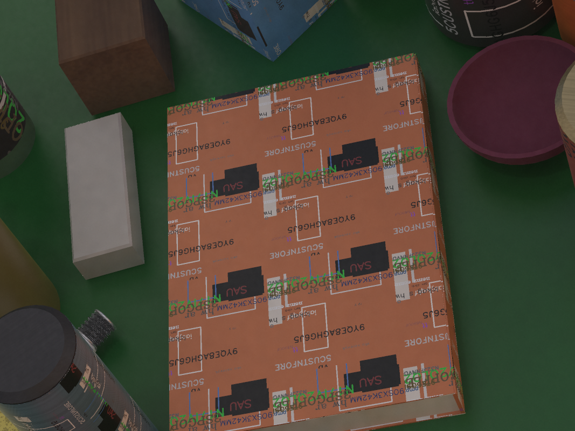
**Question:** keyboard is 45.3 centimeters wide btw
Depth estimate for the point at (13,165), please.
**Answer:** 101.9 centimeters.

